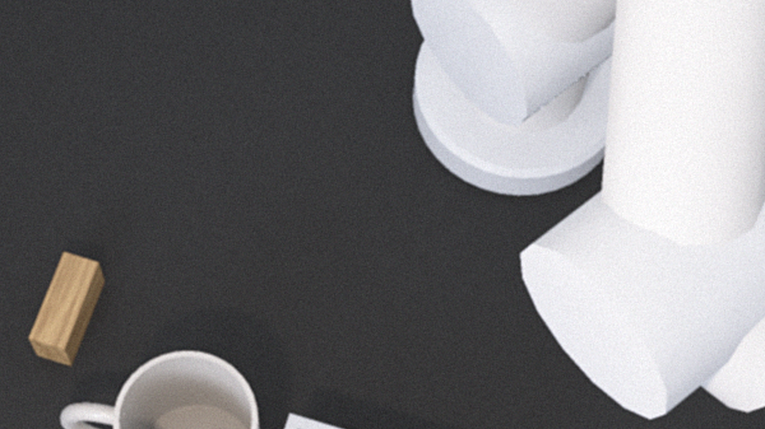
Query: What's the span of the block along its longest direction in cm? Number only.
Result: 6.4
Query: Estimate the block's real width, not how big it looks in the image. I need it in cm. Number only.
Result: 2.9
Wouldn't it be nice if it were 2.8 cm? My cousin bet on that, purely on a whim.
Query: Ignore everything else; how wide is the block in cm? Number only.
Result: 2.9
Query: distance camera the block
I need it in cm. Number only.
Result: 107.7
